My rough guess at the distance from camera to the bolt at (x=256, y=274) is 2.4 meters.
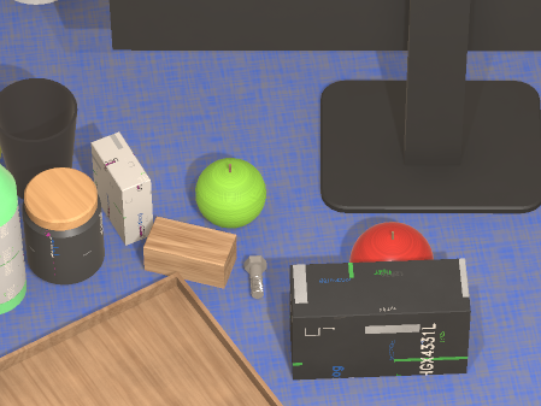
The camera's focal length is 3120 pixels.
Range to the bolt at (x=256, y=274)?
approx. 2.97 meters
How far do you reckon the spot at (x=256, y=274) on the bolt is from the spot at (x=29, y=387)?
approx. 0.24 meters
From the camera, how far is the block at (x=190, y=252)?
approx. 2.96 meters
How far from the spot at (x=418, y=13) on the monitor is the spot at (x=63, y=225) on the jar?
approx. 0.39 meters
